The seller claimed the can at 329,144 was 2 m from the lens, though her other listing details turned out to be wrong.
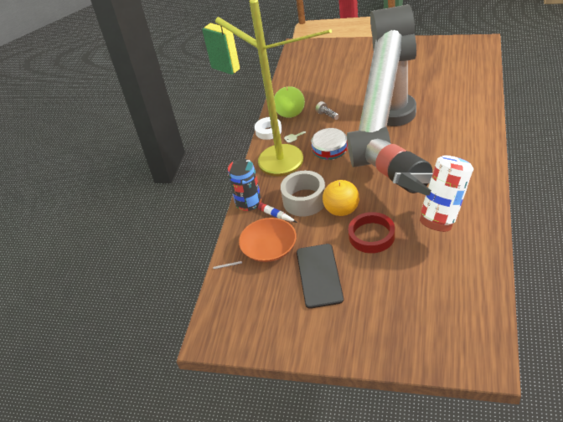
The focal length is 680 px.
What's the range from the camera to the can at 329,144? 1.61 m
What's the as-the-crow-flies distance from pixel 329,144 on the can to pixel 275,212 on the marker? 0.23 m
